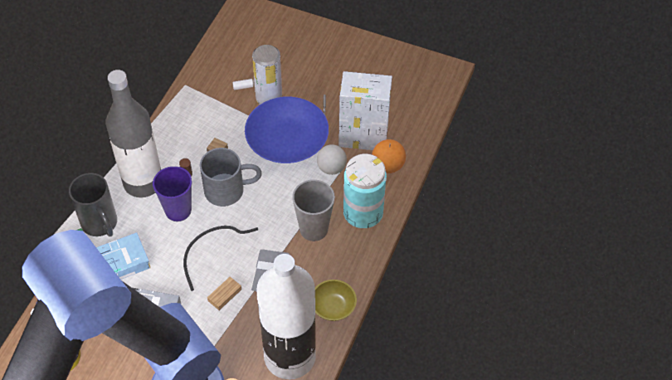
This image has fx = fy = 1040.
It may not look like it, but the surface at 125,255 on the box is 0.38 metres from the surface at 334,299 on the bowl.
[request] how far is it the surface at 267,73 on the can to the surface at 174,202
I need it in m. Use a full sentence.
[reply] A string stretched from the surface at 267,73 on the can to the surface at 174,202 would measure 0.32 metres.
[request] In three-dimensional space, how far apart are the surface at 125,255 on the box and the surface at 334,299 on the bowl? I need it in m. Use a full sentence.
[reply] Taking depth into account, the surface at 125,255 on the box and the surface at 334,299 on the bowl are 0.38 metres apart.
